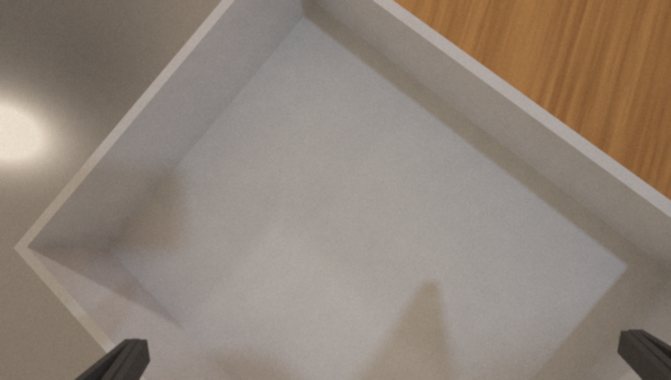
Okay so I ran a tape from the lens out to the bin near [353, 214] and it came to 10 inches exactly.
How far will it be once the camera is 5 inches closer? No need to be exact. 5 inches
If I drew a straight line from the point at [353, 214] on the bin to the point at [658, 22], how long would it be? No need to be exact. Around 7 inches
